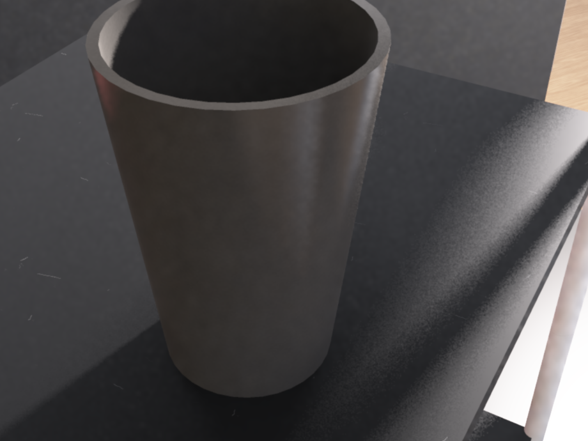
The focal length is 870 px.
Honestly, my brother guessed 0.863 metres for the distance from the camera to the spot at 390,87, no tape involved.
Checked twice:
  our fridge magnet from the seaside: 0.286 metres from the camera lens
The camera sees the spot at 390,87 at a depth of 0.391 metres.
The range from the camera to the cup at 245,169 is 0.189 metres.
